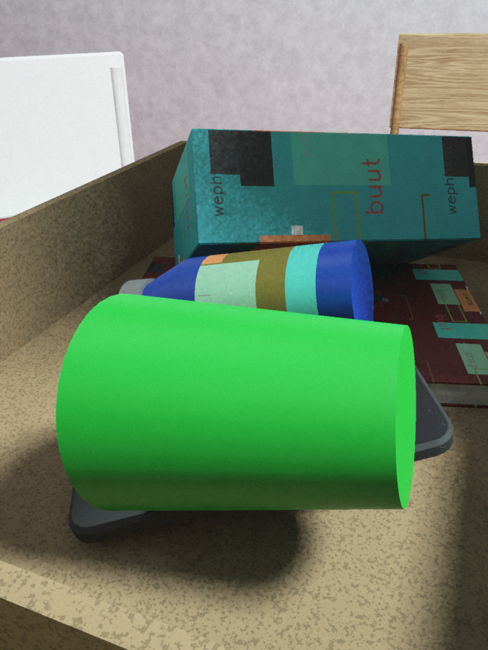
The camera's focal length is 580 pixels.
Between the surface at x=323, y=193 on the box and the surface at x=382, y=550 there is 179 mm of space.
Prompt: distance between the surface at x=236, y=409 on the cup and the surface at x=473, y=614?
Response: 106 mm

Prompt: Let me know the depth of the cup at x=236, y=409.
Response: 149 mm

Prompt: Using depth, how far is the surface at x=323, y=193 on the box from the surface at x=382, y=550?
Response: 179 mm

